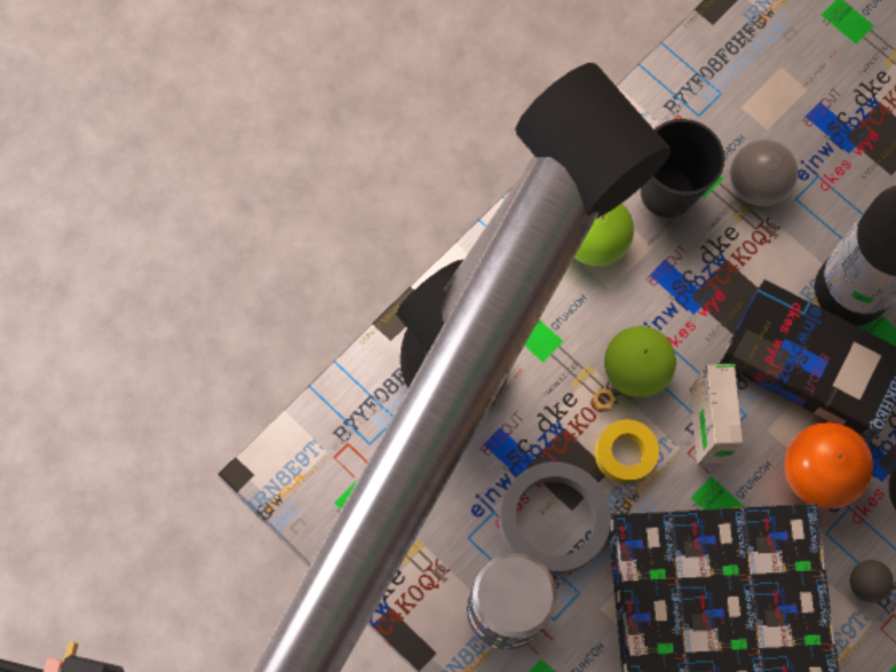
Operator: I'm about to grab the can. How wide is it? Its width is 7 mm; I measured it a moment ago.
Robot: It looks closer to 7cm, so I'd double-check that 7 mm.
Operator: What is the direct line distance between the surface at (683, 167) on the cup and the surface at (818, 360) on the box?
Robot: 24cm
